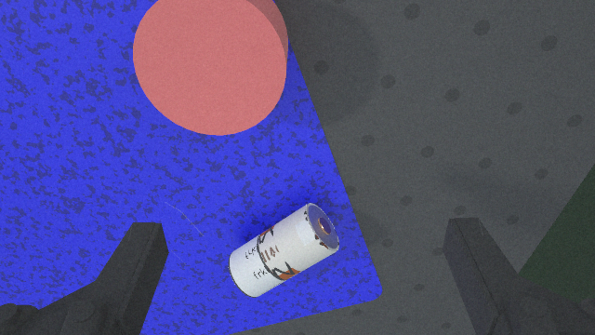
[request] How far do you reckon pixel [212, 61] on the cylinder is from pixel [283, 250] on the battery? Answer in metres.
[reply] approximately 0.093 m
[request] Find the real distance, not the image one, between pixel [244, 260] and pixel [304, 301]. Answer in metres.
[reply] approximately 0.063 m
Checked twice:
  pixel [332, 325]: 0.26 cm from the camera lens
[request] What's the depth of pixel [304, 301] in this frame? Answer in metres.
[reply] approximately 0.248 m
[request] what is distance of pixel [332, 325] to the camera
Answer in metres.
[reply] 0.26 cm can't be right. It looks like about 0.26 m.
